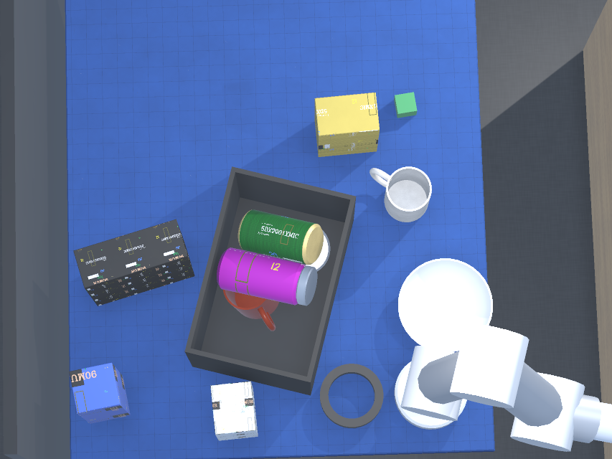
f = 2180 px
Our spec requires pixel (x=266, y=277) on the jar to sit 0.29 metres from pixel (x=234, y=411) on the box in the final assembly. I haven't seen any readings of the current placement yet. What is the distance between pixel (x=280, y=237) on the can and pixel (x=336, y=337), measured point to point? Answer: 0.27 metres
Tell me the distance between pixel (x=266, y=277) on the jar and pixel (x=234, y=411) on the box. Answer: 0.22 metres
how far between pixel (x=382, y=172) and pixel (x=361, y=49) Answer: 0.25 metres
